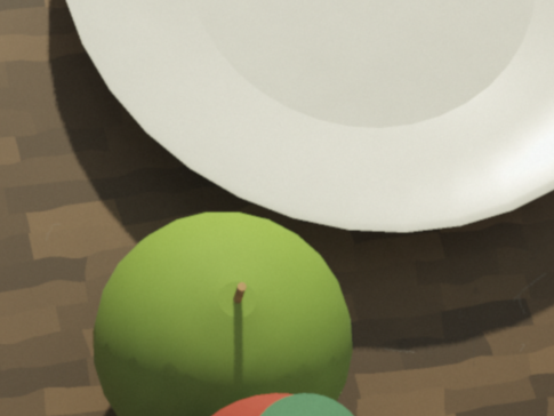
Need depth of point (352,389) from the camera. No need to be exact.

The depth is 101 cm.

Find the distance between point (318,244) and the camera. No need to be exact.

About 103 cm.

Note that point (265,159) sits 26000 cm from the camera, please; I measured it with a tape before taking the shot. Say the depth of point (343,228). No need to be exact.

Its depth is about 101 cm.

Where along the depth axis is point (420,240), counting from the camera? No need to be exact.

Close to 104 cm.

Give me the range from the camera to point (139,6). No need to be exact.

It's about 104 cm away.

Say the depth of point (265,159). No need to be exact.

It looks closer to 102 cm, so I'd double-check that 26000 cm.

